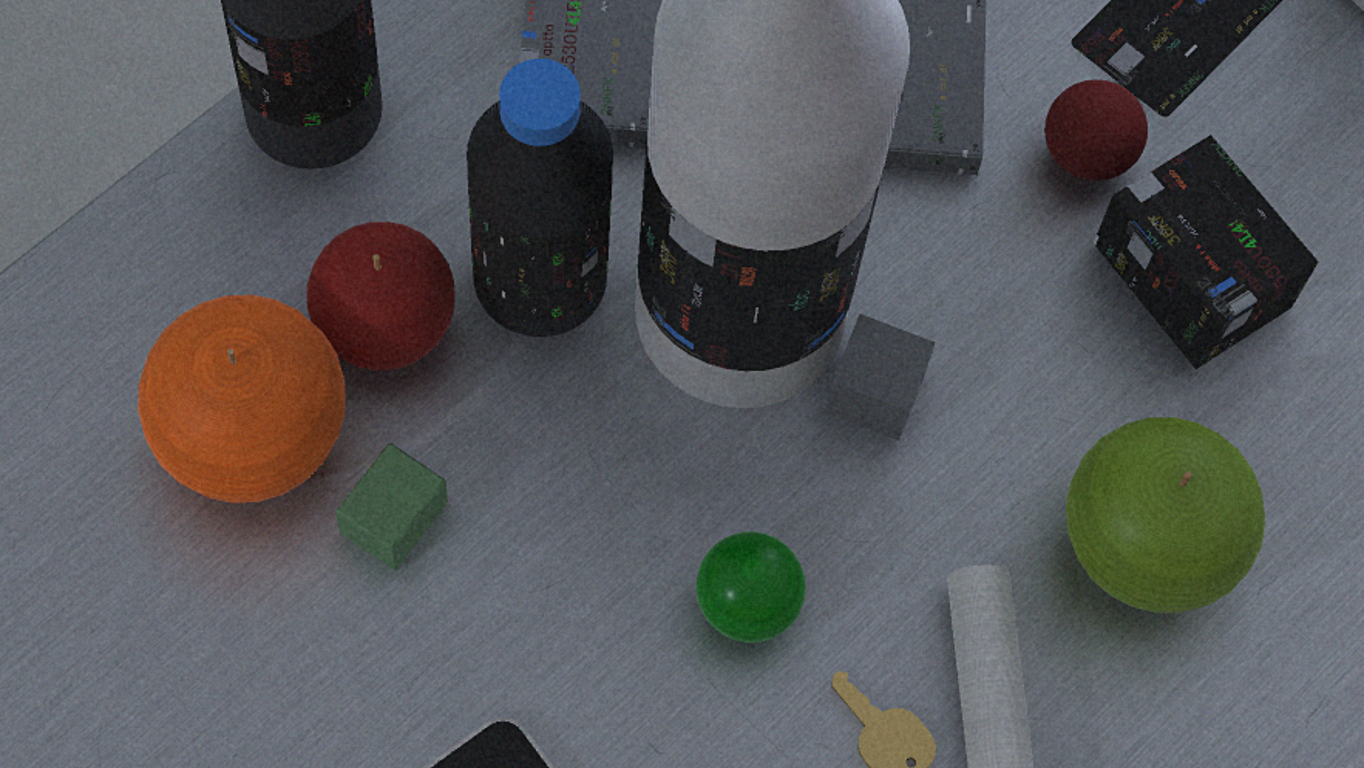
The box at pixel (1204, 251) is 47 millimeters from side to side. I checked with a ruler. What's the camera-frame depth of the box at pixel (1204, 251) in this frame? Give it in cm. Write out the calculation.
Real size ≈ 4.7 cm (from the question)
Edge pixels: (1141, 300), (1265, 200)
Size in pixels = √((1265 - 1141)² + (300 - 200)²) = 159 px
Focal length ≈ 2820 px
Depth = focal length × real size / size in pixels = 2820 × 4.7 / 159 = 83.4 cm
